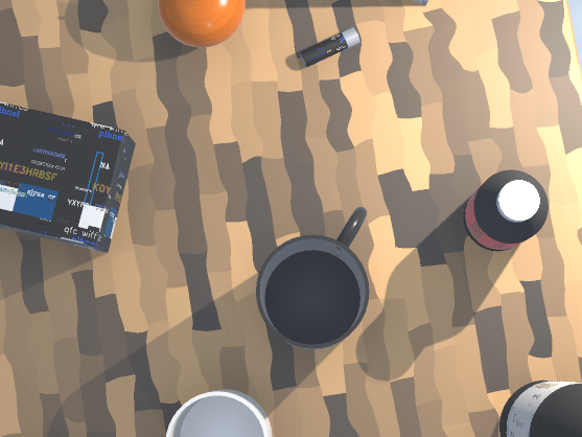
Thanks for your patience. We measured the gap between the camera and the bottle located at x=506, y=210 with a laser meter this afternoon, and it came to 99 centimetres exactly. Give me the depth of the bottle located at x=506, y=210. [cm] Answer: The camera is 99 centimetres from the bottle located at x=506, y=210.
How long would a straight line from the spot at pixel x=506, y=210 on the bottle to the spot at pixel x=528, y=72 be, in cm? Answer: It comes to 18 centimetres.
